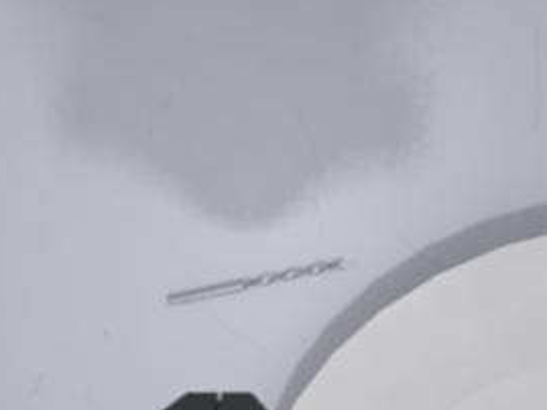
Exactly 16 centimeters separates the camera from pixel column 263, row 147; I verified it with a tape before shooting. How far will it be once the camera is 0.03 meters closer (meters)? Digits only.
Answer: 0.13
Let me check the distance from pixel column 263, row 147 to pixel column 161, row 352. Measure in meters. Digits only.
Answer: 0.08
